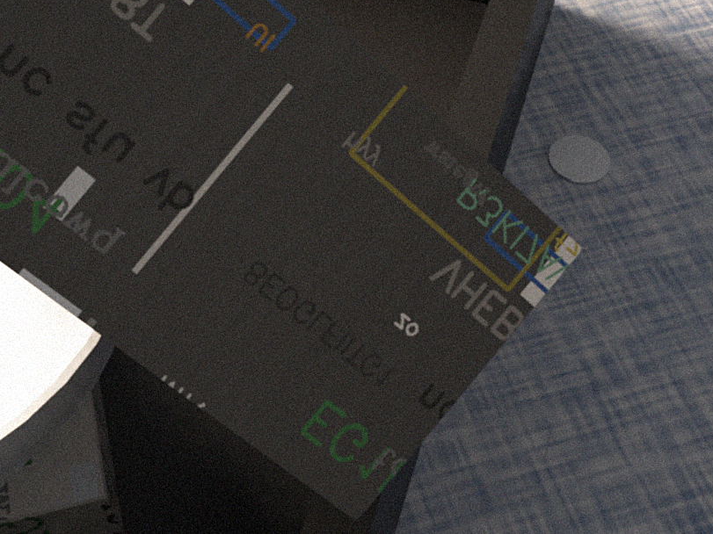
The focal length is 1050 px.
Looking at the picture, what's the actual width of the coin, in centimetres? 2.5 cm
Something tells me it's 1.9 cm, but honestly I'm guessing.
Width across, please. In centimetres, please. 2.5 cm
